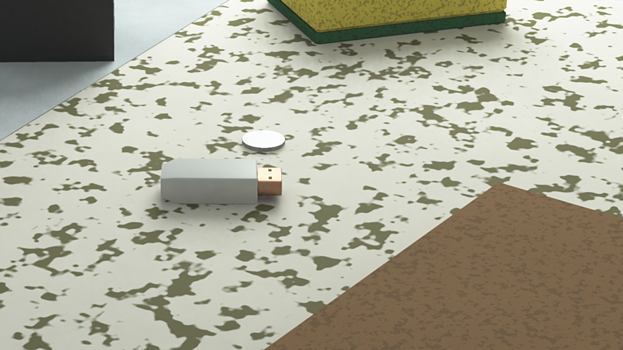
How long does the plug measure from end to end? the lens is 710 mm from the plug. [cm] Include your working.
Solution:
Distance = 71.0 cm (from the question)
Edges: (160, 180), (281, 181)
Span in the image = sqrt((281 - 160)^2 + (181 - 180)^2) = 121 px
Focal length ≈ 1780 px
True span = distance * span in the image / focal length = 71.0 * 121 / 1780 = 4.8 cm
